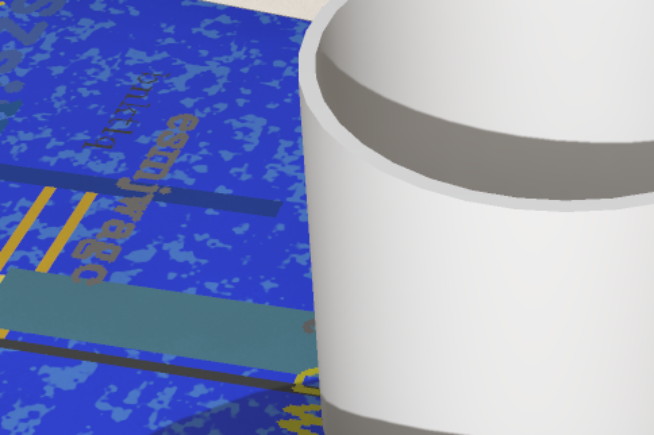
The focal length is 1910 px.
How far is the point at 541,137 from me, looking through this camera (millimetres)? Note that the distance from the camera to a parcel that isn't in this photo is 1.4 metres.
The point at 541,137 has a depth from the camera of 390 mm.

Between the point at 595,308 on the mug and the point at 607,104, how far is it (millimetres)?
The 3D distance between the point at 595,308 on the mug and the point at 607,104 comes to 87 mm.

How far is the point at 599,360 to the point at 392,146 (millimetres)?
Measured point to point, the point at 599,360 and the point at 392,146 are 83 mm apart.

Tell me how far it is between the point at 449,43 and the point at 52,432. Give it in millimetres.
Measured in 3D, the distance from the point at 449,43 to the point at 52,432 is 109 mm.

